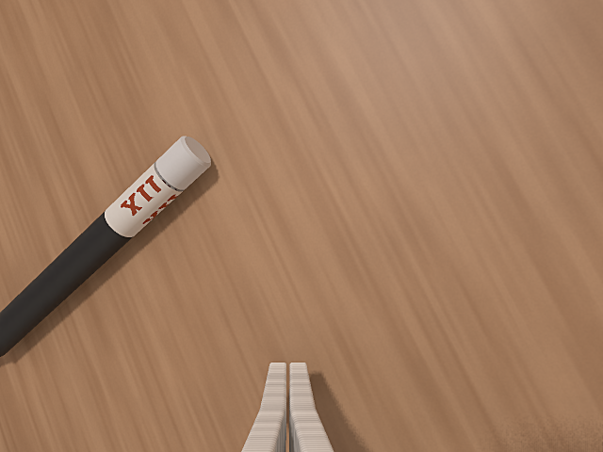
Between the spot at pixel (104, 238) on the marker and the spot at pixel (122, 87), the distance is 6 centimeters.
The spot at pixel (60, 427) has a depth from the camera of 19 centimeters.
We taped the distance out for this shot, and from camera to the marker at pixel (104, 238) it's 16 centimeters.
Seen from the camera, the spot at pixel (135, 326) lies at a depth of 17 centimeters.
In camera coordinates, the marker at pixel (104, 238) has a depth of 16 centimeters.
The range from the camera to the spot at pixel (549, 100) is 12 centimeters.
